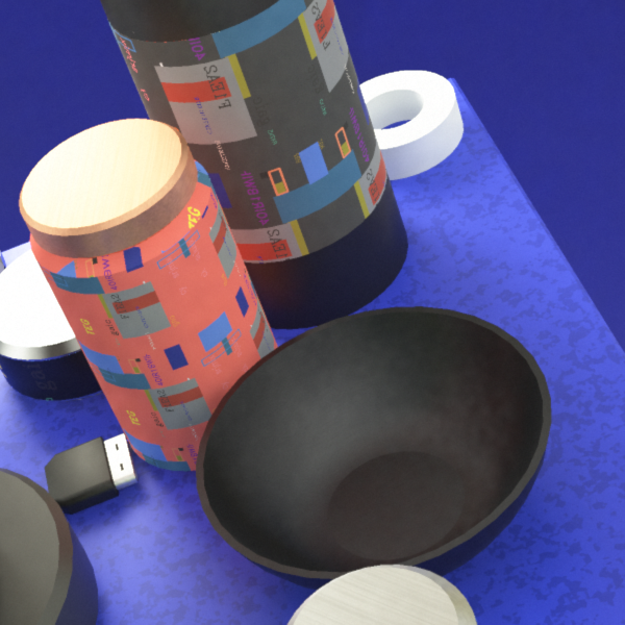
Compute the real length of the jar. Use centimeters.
11.9 centimeters
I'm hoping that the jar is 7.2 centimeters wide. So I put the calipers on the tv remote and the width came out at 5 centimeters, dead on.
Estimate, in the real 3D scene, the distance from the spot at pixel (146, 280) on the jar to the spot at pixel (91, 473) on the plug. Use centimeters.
11.4 centimeters
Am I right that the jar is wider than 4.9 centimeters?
yep
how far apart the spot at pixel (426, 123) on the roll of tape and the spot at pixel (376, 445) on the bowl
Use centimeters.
19.1 centimeters
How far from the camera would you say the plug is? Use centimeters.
68.2 centimeters
